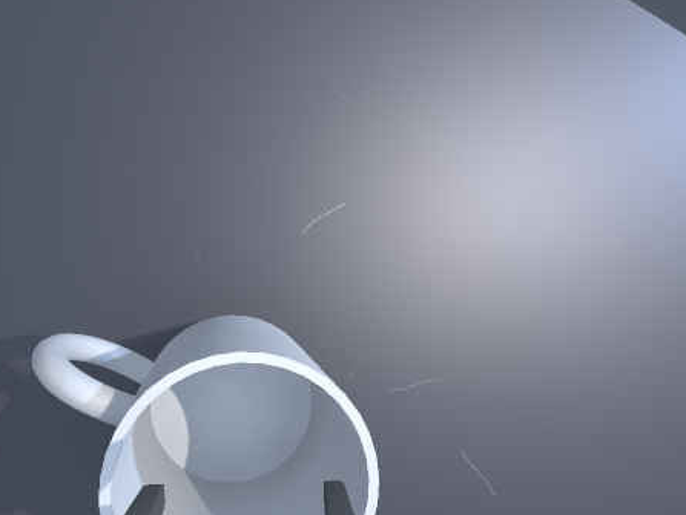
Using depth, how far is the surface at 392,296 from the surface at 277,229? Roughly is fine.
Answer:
6 centimeters.
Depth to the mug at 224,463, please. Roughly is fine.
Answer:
26 centimeters.
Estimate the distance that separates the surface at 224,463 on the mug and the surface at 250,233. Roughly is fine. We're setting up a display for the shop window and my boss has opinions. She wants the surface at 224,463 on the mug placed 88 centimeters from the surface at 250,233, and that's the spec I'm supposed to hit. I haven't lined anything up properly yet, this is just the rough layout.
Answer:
10 centimeters.
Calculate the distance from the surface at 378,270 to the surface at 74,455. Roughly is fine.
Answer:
16 centimeters.
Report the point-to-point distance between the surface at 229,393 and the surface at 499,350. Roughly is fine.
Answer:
13 centimeters.
